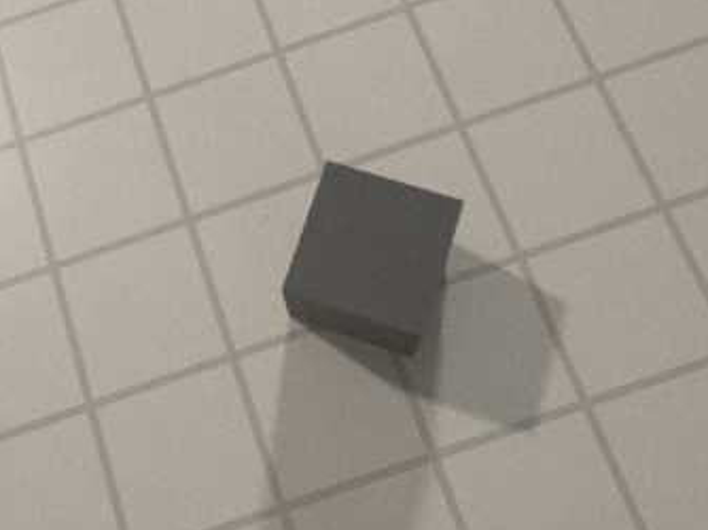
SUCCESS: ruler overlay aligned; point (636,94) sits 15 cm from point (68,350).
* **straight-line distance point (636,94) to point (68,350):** 15 cm
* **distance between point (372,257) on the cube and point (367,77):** 6 cm
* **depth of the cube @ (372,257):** 19 cm
